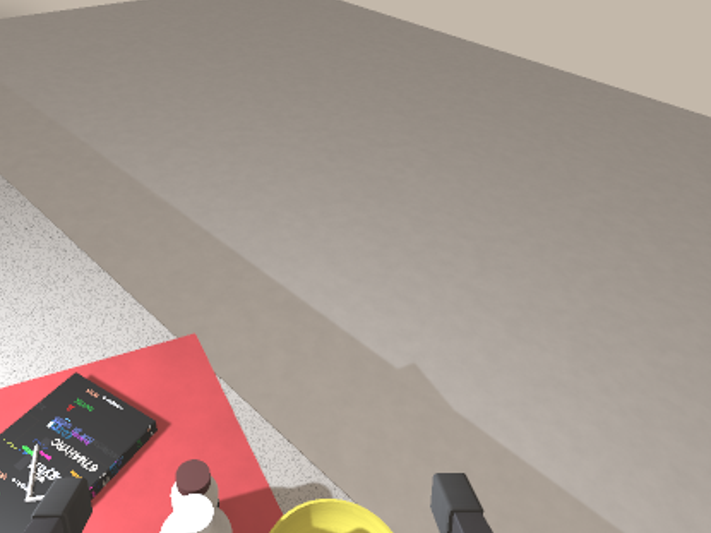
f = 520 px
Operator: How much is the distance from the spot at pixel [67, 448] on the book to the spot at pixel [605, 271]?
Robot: 2.252 m
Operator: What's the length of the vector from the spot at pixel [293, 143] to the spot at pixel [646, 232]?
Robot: 1.772 m
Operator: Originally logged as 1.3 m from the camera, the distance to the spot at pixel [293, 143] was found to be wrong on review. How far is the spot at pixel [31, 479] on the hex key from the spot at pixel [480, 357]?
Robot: 1.522 m
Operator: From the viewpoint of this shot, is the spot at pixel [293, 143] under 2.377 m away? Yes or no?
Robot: No
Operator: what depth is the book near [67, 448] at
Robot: 0.502 m
